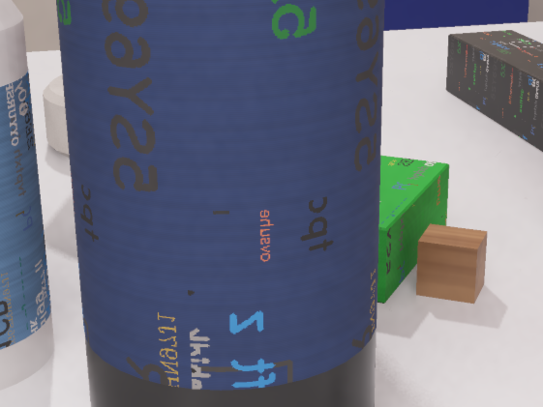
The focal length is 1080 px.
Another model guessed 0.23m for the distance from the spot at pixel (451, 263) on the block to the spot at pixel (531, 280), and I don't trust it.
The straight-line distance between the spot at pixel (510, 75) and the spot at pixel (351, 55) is 0.38m.
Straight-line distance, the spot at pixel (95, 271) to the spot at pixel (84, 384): 0.09m.
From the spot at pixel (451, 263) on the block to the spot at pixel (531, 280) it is 0.04m.
